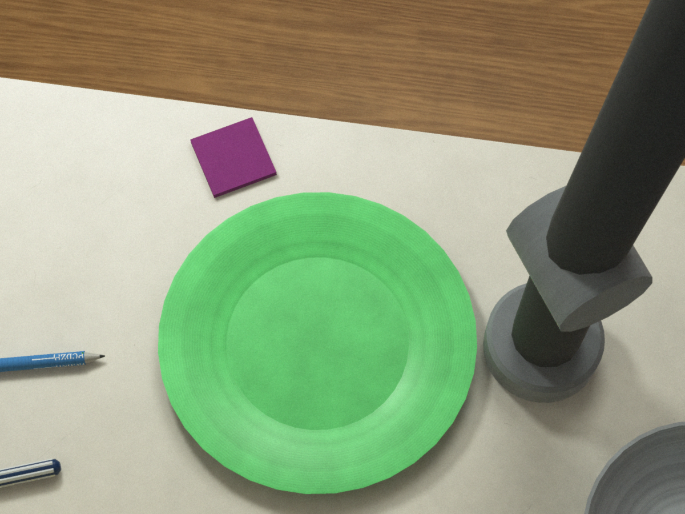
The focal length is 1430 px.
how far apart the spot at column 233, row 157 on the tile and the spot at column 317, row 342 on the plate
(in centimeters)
Approx. 19 cm.
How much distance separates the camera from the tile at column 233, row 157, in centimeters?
Approx. 125 cm.
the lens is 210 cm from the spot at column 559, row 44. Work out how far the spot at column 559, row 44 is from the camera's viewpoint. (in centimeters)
210 cm.
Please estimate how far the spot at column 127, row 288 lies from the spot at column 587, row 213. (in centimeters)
Approx. 47 cm.
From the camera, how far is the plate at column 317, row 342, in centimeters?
Approx. 121 cm.
